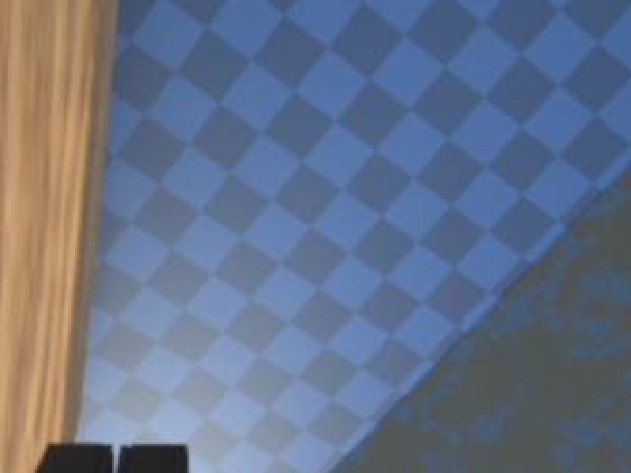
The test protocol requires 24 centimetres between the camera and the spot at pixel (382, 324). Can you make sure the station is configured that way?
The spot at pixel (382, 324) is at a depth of 19 centimetres.
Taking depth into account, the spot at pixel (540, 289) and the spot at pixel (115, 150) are 96 centimetres apart.
